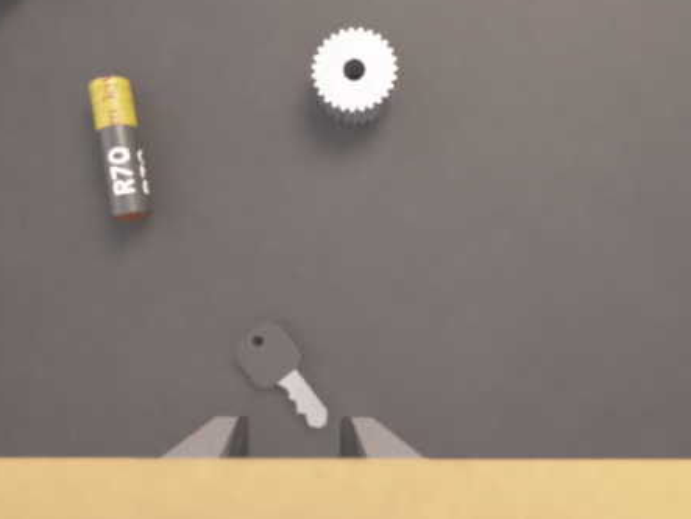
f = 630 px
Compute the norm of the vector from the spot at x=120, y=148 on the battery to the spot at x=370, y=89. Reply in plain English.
I'd say 90 millimeters.
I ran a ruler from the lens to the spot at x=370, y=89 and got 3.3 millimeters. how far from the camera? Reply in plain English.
Roughly 215 millimeters. The 3.3 millimeters figure must have the wrong number or unit.
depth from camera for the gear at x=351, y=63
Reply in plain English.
Its depth is about 220 millimeters.
